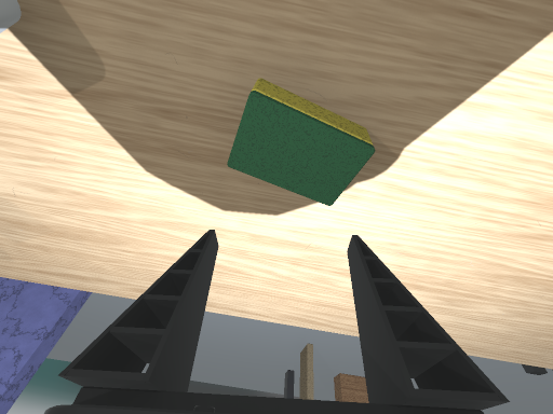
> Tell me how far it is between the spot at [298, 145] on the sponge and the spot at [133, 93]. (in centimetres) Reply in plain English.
Around 13.2 cm, point to point.
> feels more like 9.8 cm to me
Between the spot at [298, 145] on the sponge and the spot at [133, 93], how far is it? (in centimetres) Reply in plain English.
Roughly 13.2 cm in a straight line.
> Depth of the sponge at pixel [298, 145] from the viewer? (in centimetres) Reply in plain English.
16 cm from the camera.
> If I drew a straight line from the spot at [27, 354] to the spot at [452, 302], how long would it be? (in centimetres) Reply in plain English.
About 161 cm, straight-line.
